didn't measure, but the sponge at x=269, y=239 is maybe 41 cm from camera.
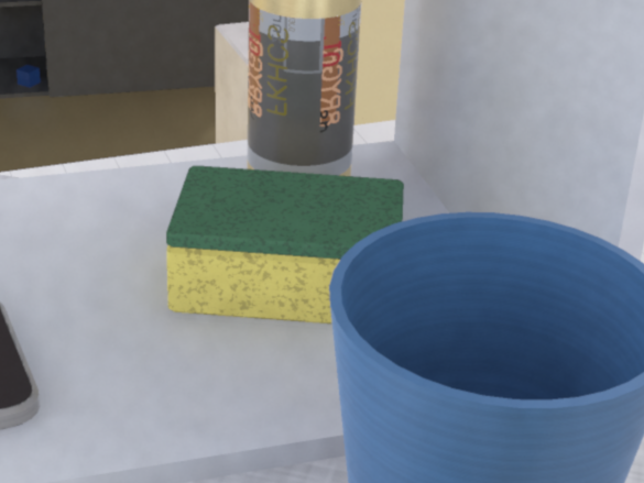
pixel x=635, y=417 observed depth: 30 cm
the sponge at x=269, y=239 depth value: 45 cm
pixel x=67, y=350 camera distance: 45 cm
